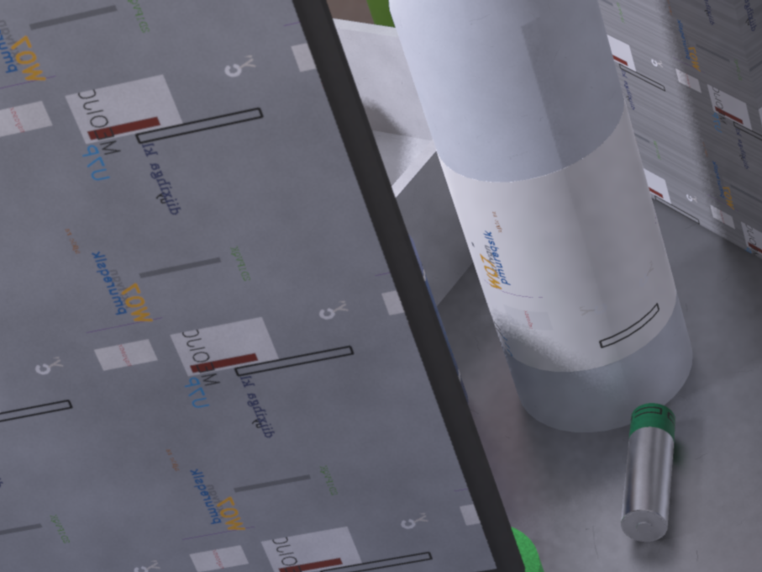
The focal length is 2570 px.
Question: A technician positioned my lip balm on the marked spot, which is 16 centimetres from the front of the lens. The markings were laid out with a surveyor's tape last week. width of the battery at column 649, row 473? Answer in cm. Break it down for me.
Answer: Distance: about 116.9 cm
Endpoints: (625, 470), (671, 474)
Span in pixels = sqrt((671 - 625)^2 + (474 - 470)^2) = 46 px
Physical span = distance * span in pixels / focal length = 116.9 * 46 / 2570 = 2.1 cm
